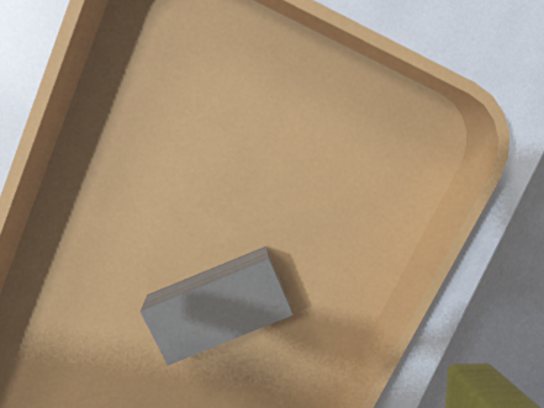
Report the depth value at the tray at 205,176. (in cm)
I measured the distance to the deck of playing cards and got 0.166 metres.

18.8 centimeters.

